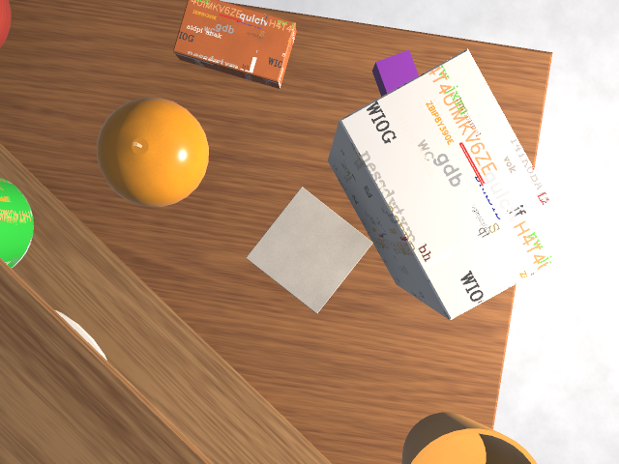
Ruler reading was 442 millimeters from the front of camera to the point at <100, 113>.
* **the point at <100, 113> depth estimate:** 442 millimeters
